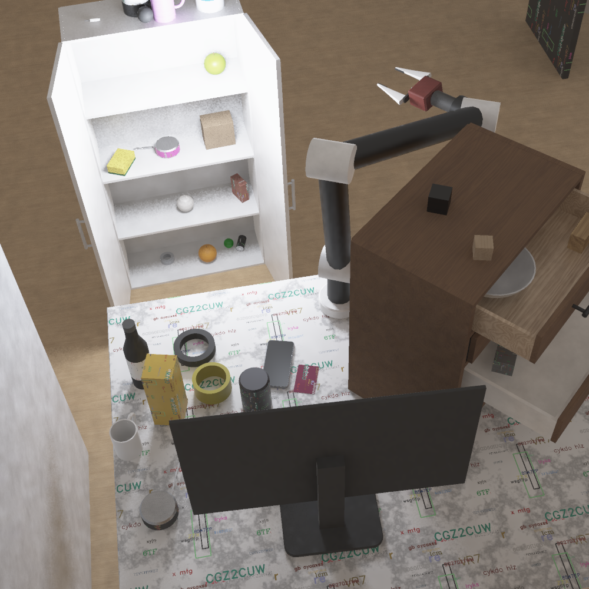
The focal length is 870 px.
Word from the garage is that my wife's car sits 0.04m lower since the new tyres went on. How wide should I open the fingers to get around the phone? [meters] 0.07m
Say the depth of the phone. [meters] 2.25m
